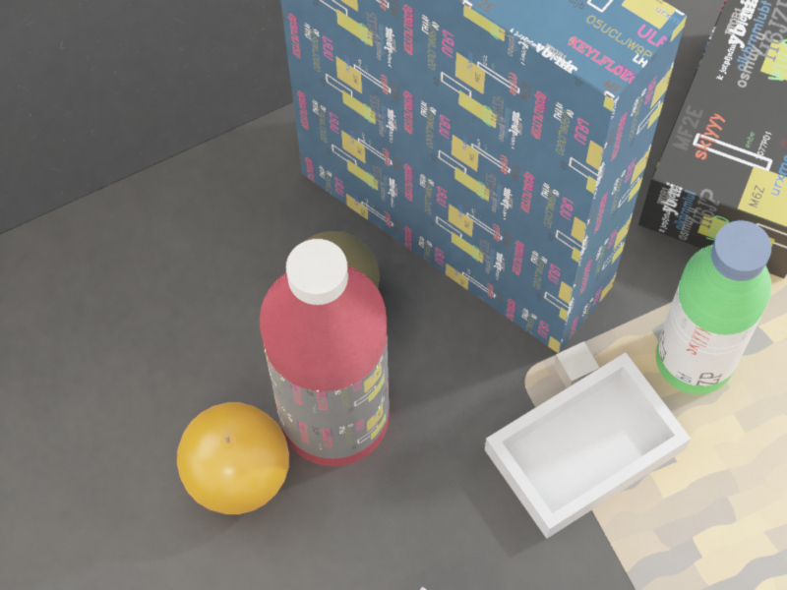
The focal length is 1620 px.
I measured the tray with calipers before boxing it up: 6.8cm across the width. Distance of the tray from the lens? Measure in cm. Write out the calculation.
True size ≈ 6.8 cm, as given
Edges: (556, 395), (618, 492)
Apparent size = √((618 - 556)² + (492 - 395)²) = 115 px
Depth = focal length × true size / apparent size = 1620 × 6.8 / 115 = 95.8 cm
